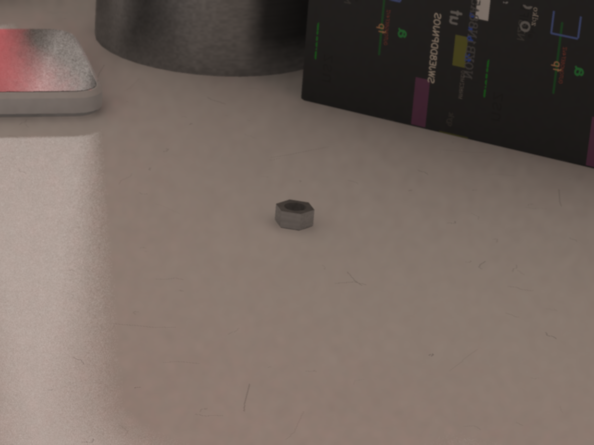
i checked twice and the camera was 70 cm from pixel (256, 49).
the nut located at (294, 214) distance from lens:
57.5 cm
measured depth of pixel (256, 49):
70 cm
